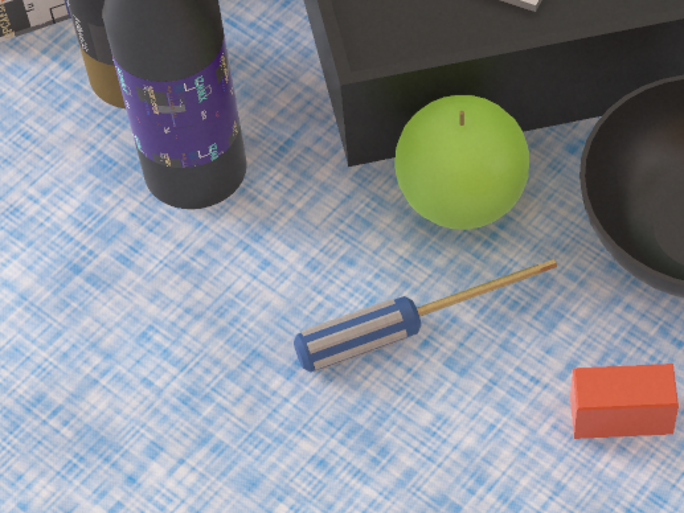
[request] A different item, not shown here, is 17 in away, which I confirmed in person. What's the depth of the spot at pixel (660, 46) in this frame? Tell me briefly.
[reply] Relative to the camera, the spot at pixel (660, 46) sits at a depth of 40.9 in.
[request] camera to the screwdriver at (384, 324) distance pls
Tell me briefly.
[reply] The distance from the camera to the screwdriver at (384, 324) is 38.7 in.
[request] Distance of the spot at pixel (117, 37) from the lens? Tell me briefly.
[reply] The distance from the camera to the spot at pixel (117, 37) is 37.5 in.
